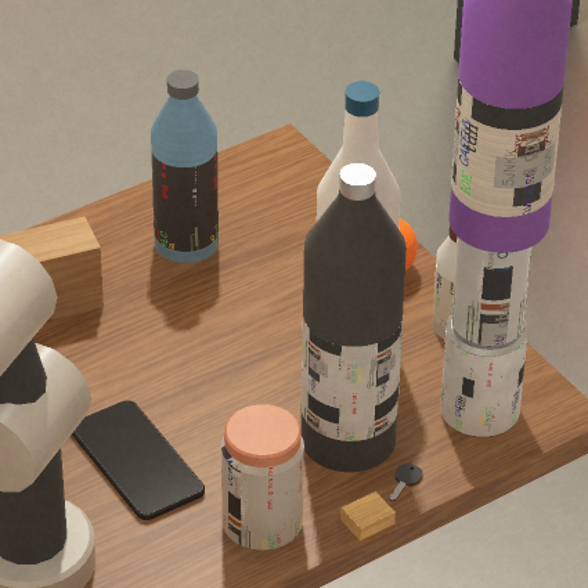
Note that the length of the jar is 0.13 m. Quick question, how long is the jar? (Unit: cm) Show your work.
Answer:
True span = 13.0 cm (given)
No estimate is needed, so the answer is 13.0 cm.
